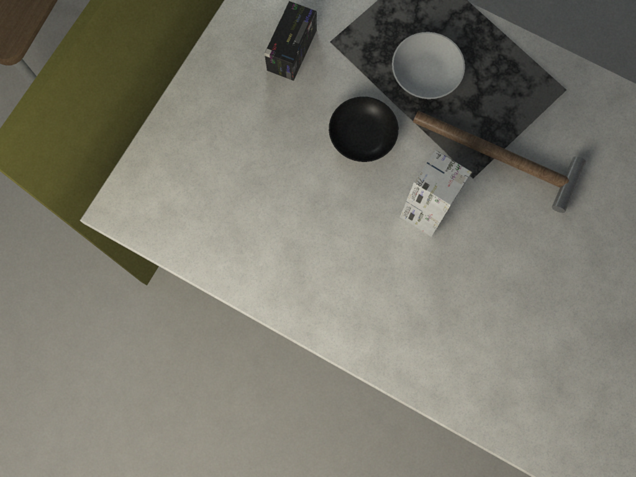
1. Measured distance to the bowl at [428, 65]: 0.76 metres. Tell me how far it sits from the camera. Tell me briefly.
It's 0.76 metres away.
